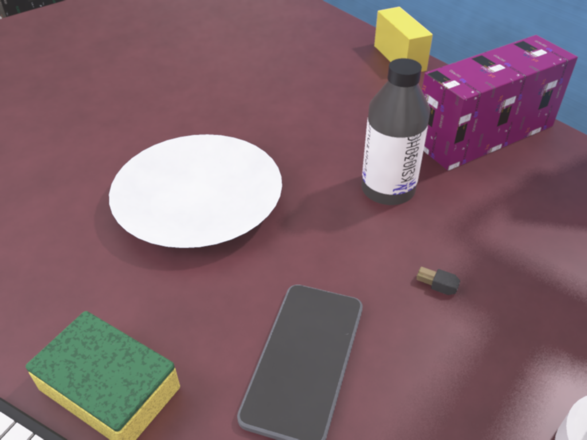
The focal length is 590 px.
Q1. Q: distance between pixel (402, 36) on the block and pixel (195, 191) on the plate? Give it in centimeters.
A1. From pixel (402, 36) on the block to pixel (195, 191) on the plate it is 36.4 cm.

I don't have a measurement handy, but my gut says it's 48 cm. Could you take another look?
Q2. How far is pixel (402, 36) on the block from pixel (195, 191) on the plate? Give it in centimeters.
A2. The vector from pixel (402, 36) on the block to pixel (195, 191) on the plate has a length of 36.4 cm.

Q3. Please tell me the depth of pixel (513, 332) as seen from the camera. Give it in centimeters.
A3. The distance between the lens and pixel (513, 332) is 50.3 cm.

